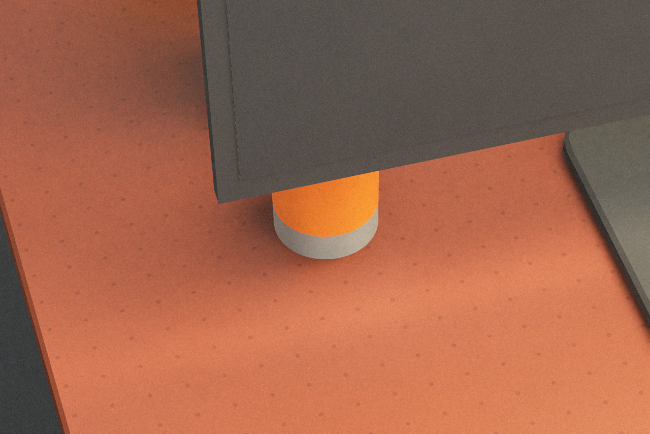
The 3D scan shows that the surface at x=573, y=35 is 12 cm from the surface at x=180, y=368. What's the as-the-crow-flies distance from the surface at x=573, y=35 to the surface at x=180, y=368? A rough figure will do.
12 cm

